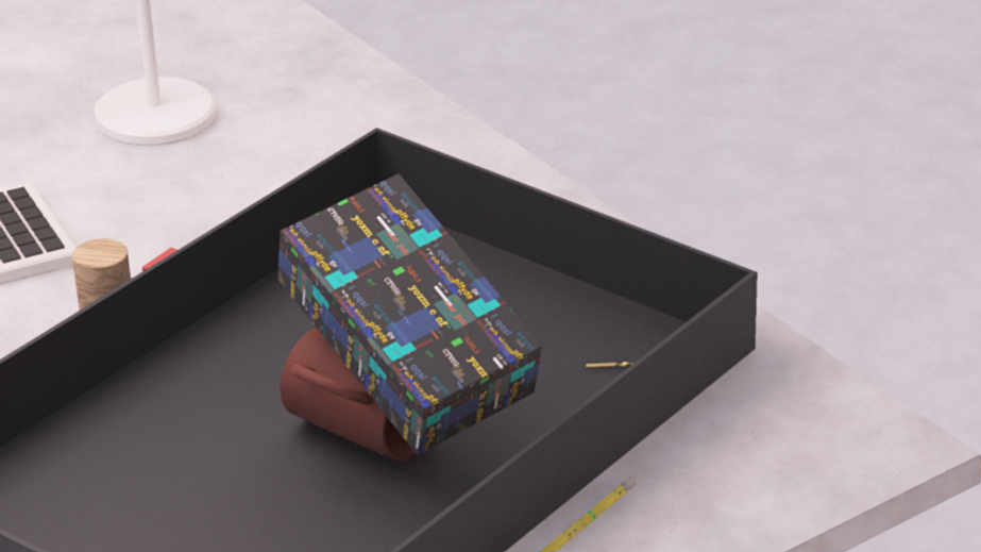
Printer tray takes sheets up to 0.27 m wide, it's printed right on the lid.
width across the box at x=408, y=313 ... 0.12 m
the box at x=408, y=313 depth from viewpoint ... 2.14 m
